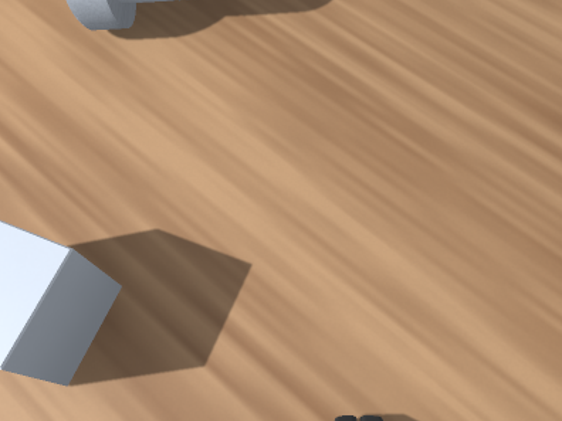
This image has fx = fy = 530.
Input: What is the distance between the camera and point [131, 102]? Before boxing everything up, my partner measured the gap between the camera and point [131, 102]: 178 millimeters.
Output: 178 millimeters
